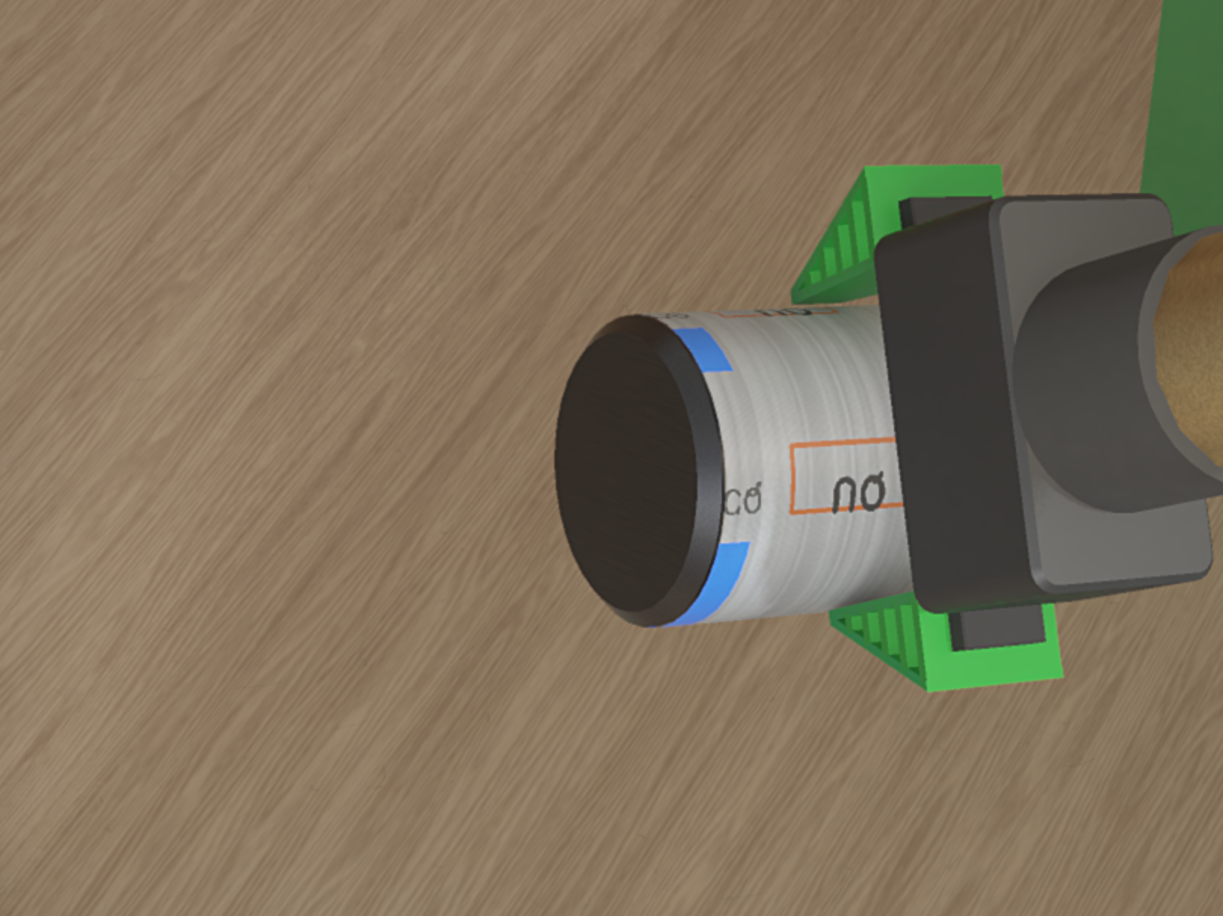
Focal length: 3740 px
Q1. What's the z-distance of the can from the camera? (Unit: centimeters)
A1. 85.3 centimetres.

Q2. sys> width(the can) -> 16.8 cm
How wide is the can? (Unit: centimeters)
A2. 16.8 centimetres.

